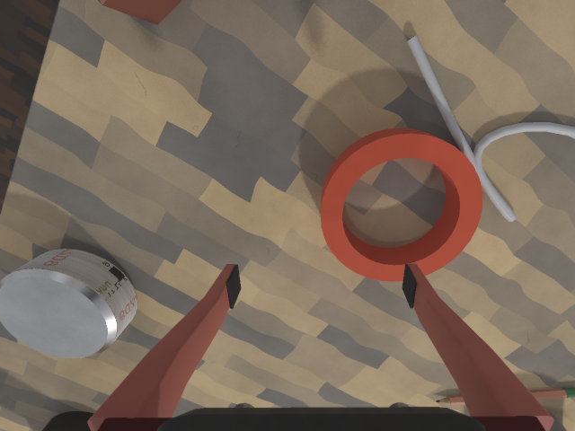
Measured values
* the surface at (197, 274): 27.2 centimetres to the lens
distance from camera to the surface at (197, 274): 27.2 centimetres
